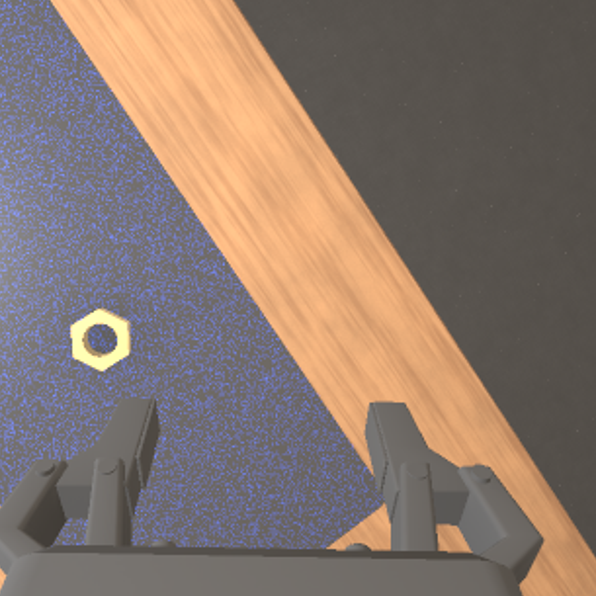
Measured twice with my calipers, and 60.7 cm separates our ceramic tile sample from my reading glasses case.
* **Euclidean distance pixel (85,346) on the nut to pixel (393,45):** 121.1 cm
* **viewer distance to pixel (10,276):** 34.9 cm
